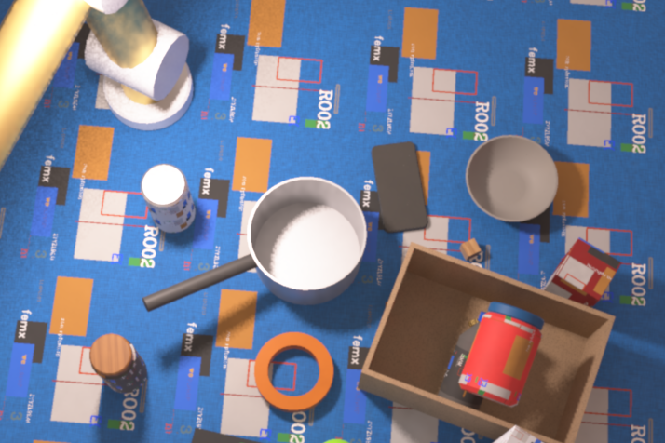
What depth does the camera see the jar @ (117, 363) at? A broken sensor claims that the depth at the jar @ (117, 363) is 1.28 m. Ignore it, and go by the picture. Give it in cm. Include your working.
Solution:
Real span ≈ 5.8 cm
Edge pixels: (102, 379), (133, 348)
Apparent span = √((133 - 102)² + (379 - 348)²) = 44 px
Focal length ≈ 1080 px
Distance from the camera = focal length × real span / apparent span = 1080 × 5.8 / 44 = 142.4 cm
